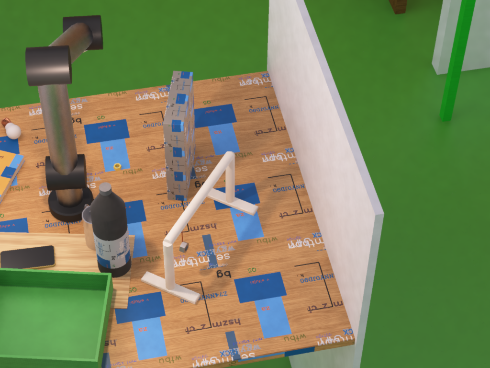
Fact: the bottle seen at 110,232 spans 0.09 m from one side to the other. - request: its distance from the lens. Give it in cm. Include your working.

Real span ~ 9.0 cm (your figure)
Edges: (93, 232), (127, 227)
Span in pixels = sqrt((127 - 93)**2 + (232 - 227)**2) = 34 px
Focal length ~ 1150 px
Depth = focal length * real span / span in pixels = 1150 * 9.0 / 34 = 304.4 cm
